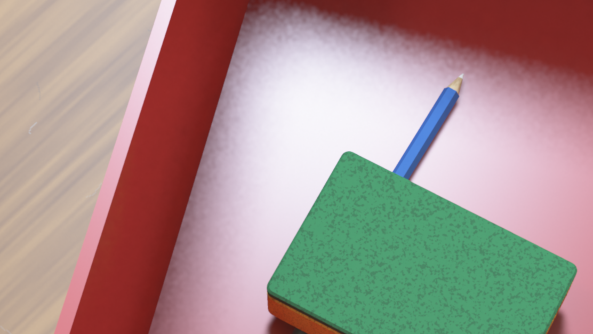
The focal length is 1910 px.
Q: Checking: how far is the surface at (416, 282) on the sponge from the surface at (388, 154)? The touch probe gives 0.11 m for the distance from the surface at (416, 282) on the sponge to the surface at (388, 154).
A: 0.11 m
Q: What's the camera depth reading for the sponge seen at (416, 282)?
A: 0.993 m
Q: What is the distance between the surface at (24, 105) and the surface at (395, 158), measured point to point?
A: 0.215 m
